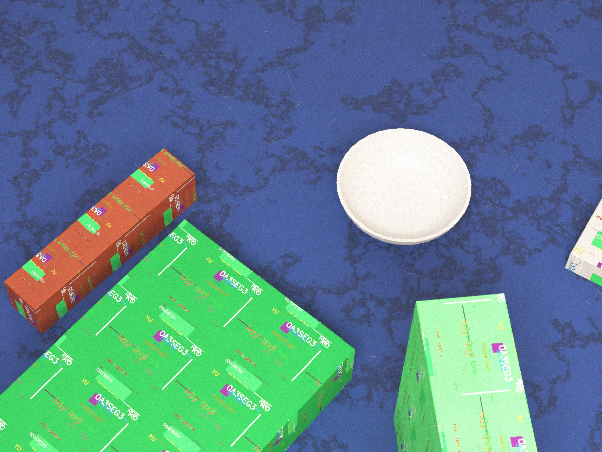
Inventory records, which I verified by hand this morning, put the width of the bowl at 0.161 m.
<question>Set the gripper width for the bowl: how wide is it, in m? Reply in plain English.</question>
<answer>The width of the bowl is 0.161 metres.</answer>
